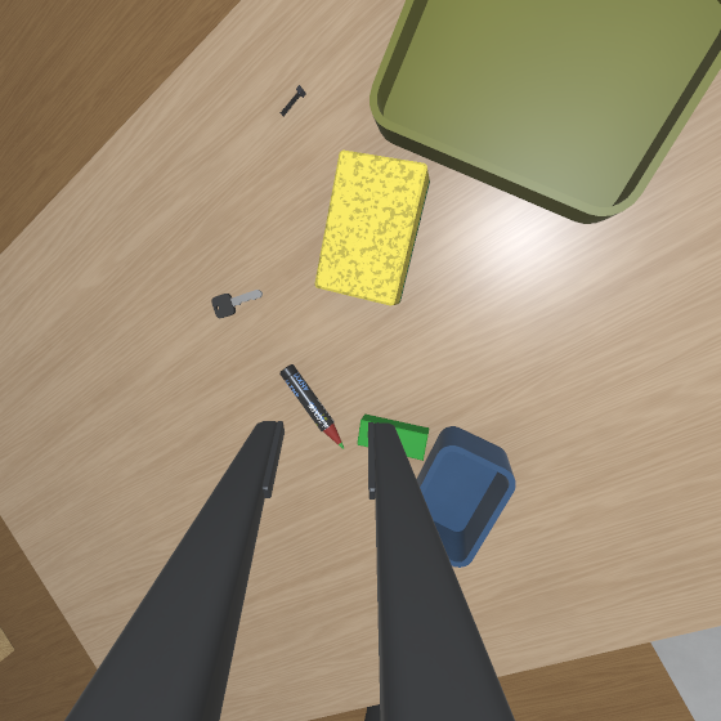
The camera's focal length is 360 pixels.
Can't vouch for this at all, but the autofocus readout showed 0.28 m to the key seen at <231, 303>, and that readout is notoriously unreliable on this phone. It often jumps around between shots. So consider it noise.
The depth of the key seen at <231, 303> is 0.35 m.
